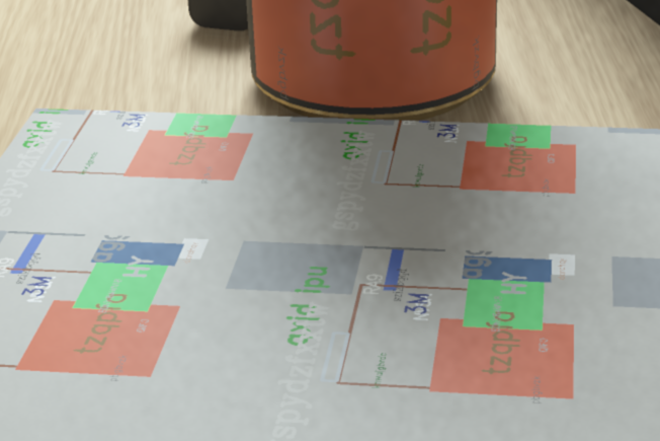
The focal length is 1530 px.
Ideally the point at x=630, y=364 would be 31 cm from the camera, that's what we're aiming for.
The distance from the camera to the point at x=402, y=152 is 33.2 cm.
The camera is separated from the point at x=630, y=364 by 26 cm.
